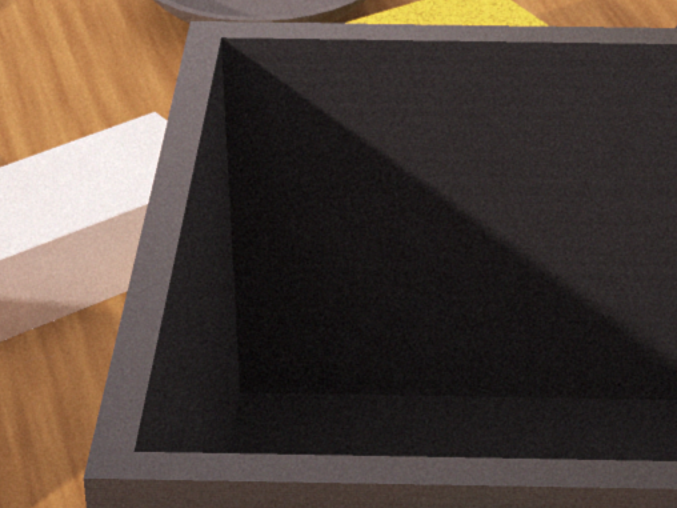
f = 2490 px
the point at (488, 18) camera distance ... 84.8 cm
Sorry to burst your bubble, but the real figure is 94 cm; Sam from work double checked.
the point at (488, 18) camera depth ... 94 cm
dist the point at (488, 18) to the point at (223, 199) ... 22.2 cm
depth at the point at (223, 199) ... 75.1 cm
